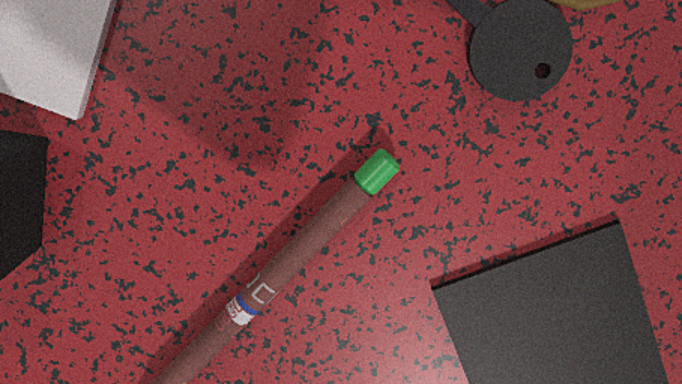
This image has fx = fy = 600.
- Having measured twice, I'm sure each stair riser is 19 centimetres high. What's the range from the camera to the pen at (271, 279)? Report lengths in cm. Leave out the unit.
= 15.8
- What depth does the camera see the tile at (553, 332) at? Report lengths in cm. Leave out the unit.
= 17.1
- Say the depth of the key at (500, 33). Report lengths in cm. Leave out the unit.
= 14.5
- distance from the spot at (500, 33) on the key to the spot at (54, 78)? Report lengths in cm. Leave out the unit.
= 10.9
